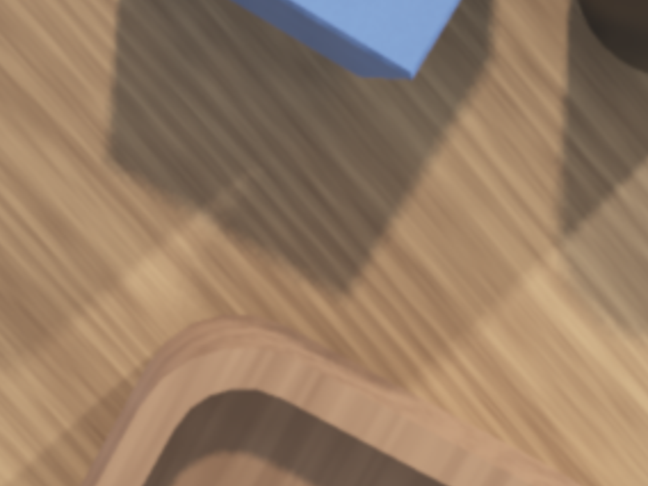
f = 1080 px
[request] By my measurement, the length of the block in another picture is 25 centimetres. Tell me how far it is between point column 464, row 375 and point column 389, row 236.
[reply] 3 centimetres
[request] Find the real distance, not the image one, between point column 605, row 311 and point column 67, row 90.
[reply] 10.8 centimetres
